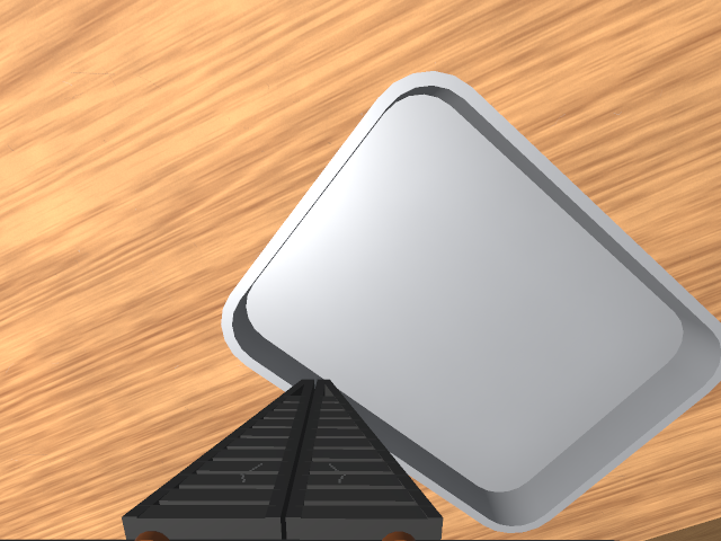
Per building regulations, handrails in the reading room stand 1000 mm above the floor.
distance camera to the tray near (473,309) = 231 mm
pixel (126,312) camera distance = 236 mm
